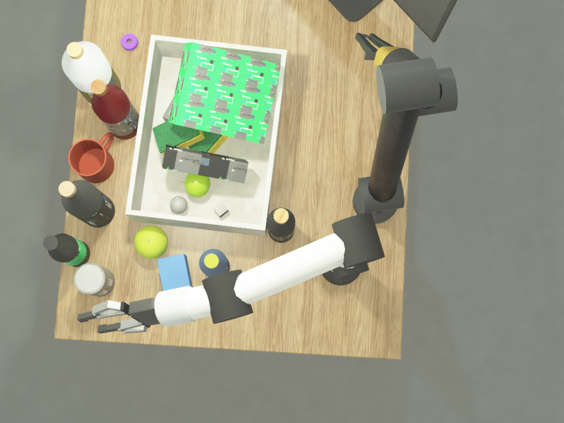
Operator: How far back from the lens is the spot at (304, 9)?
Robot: 6.8 feet
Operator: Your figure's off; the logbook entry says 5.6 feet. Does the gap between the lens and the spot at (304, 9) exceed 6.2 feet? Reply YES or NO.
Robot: NO
